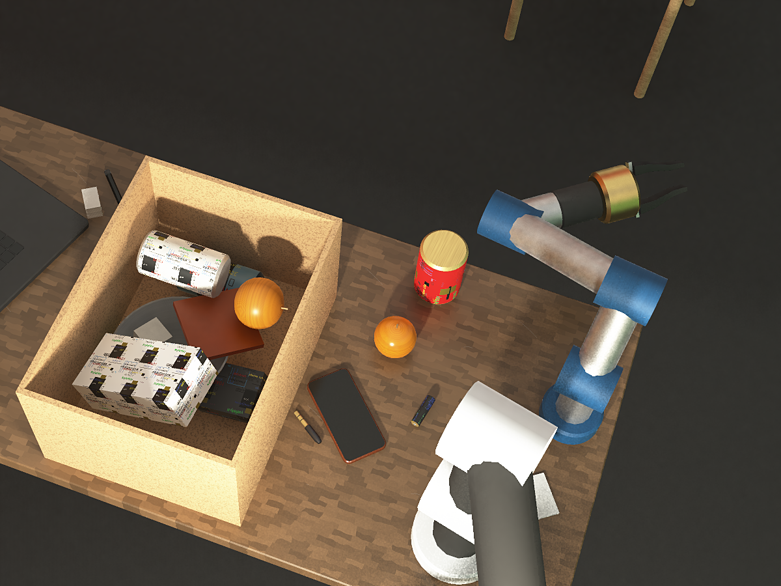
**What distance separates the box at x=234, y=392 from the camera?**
1.75 m.

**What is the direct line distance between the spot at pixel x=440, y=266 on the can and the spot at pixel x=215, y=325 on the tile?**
0.35 m.

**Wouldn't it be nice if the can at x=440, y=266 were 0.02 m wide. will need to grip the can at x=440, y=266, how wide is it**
0.07 m.

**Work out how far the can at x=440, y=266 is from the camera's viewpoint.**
1.81 m.

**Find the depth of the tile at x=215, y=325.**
1.73 m.

